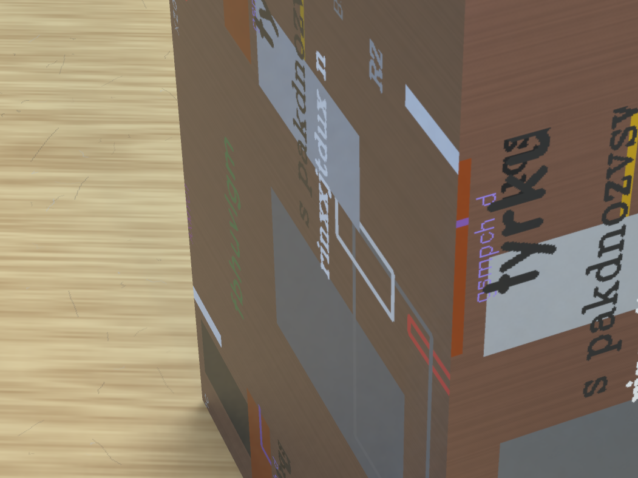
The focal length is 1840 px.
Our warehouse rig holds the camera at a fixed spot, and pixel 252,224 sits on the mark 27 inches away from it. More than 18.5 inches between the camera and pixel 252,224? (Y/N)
Y.
